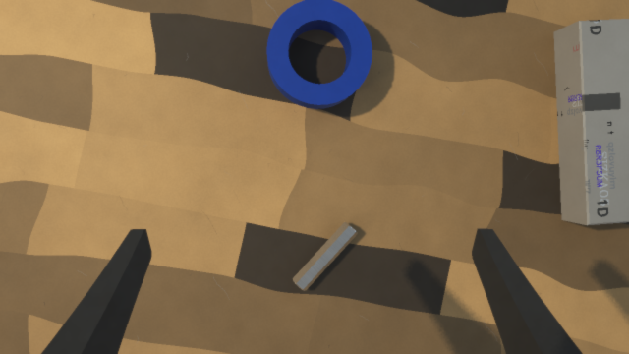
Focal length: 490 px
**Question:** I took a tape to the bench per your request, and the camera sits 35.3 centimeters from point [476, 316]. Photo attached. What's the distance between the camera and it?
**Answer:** 35.3 centimeters

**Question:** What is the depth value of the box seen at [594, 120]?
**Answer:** 32.2 centimeters

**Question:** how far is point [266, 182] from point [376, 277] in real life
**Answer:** 10.4 centimeters

